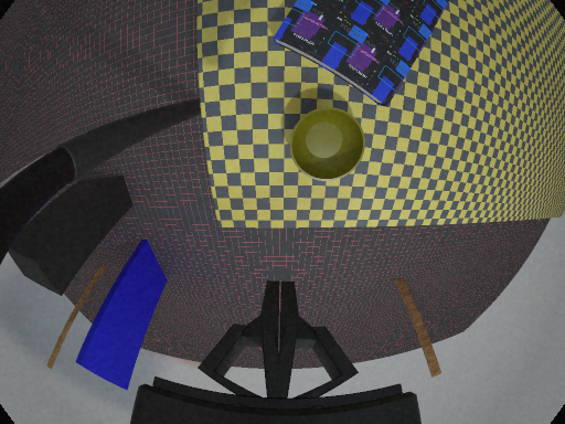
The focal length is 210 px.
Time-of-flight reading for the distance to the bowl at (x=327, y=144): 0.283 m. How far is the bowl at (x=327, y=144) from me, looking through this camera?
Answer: It's 0.283 m.
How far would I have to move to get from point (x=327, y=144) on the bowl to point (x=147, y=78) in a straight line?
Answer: It comes to 1.209 m.
